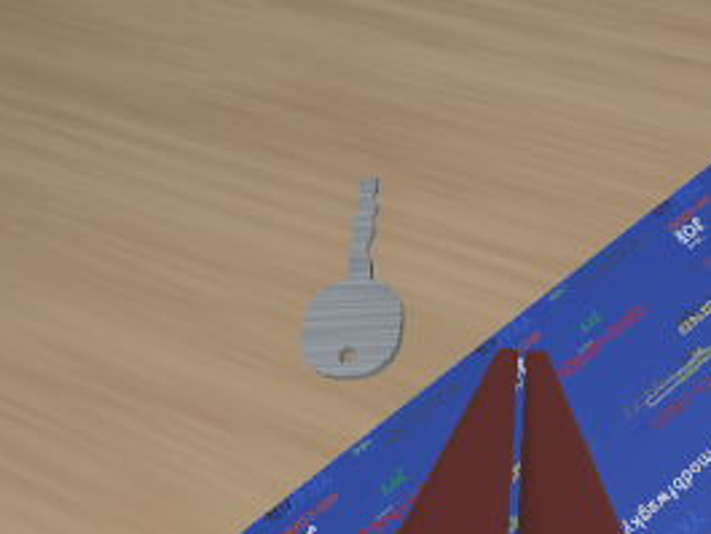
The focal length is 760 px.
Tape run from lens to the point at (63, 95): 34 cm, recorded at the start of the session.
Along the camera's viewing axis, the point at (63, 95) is 34 cm out.
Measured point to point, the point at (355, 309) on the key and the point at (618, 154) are 10 cm apart.
